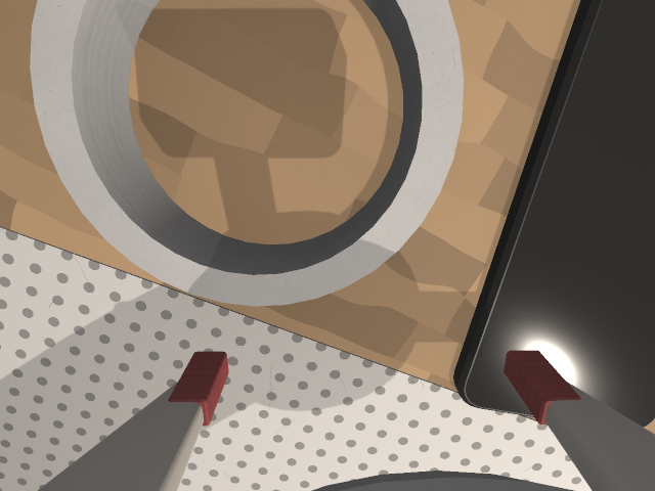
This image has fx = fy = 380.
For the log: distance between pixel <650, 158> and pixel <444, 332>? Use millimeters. 74
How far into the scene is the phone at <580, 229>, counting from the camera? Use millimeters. 107
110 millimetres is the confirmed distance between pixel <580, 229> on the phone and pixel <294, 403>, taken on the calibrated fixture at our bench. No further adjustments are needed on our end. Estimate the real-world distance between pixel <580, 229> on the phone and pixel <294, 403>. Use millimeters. 110
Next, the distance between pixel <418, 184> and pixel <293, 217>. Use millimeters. 43
